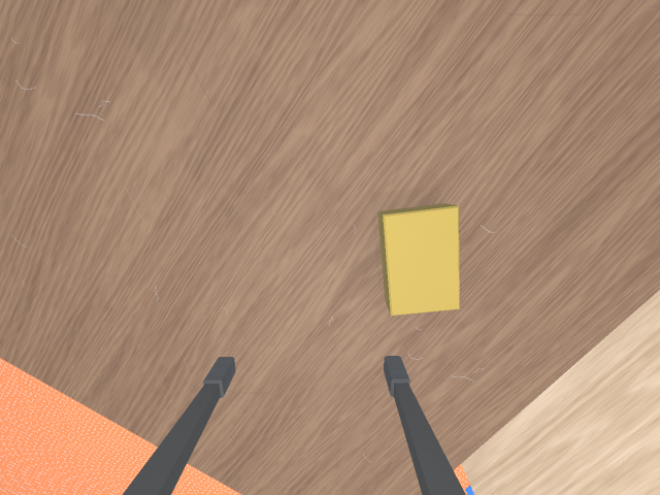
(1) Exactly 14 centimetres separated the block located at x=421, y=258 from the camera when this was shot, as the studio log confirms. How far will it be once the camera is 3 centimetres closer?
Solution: 11 centimetres
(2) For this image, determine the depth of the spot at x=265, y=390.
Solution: 18.7 centimetres
